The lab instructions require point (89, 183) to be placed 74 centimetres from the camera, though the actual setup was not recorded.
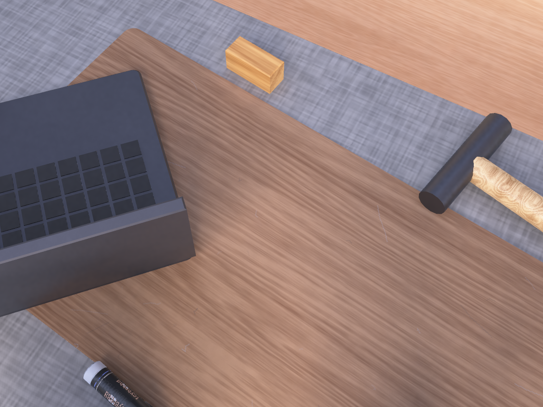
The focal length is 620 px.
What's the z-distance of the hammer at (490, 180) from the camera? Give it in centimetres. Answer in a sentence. The scene depth at the hammer at (490, 180) is 54.3 centimetres.
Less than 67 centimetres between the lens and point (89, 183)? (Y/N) Y
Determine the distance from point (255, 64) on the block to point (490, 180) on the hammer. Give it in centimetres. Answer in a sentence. From point (255, 64) on the block to point (490, 180) on the hammer it is 24.1 centimetres.
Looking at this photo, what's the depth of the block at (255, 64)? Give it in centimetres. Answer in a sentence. The scene depth at the block at (255, 64) is 59.4 centimetres.
